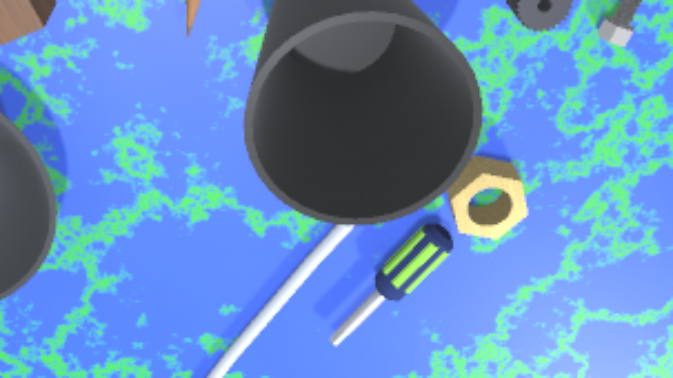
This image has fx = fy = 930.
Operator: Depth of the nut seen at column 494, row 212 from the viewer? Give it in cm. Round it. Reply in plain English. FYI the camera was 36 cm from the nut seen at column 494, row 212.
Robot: The scene depth at the nut seen at column 494, row 212 is 36 cm.
